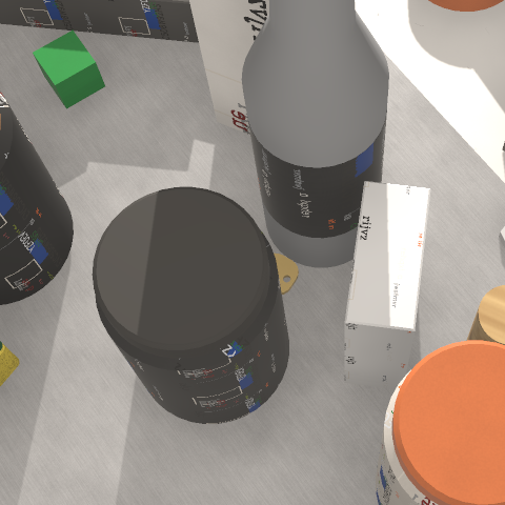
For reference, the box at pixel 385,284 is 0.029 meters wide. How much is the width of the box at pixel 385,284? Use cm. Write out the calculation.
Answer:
True span ~ 2.9 cm (as stated)
So the width is 2.9 cm.
